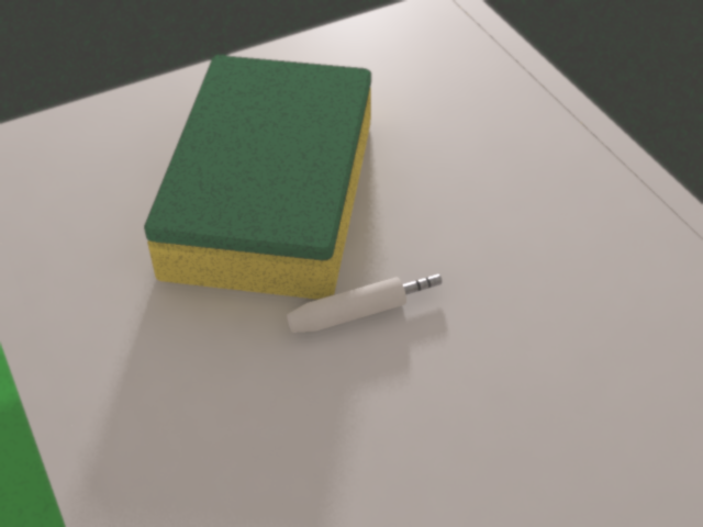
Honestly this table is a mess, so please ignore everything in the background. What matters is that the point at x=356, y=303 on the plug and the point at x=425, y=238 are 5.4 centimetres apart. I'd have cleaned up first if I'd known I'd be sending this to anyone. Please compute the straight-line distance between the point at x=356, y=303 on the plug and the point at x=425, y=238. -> 5.4 centimetres.
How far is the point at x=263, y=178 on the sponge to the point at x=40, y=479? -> 70.6 centimetres.
